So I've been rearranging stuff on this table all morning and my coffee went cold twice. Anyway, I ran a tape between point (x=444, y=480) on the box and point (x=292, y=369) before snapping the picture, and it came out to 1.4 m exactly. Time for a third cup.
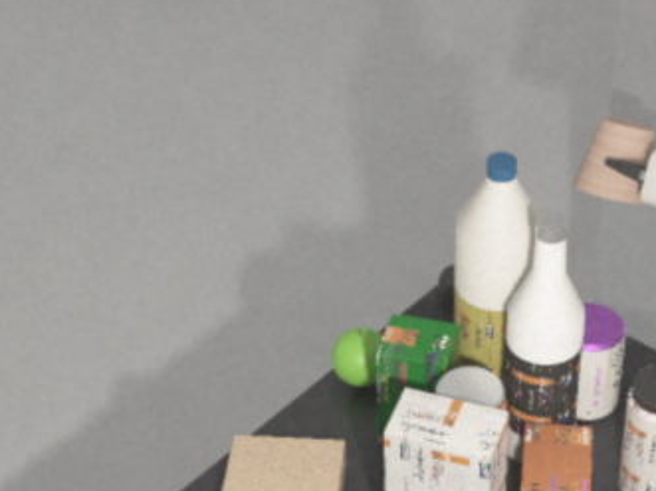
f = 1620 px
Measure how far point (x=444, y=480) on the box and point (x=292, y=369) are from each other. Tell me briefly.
Going straight from point (x=444, y=480) on the box to point (x=292, y=369) covers 1.4 m.
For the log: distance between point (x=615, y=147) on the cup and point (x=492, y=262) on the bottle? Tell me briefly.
Point (x=615, y=147) on the cup and point (x=492, y=262) on the bottle are 0.24 m apart.
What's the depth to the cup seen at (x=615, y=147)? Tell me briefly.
Measured from the camera, the cup seen at (x=615, y=147) is 1.72 m away.
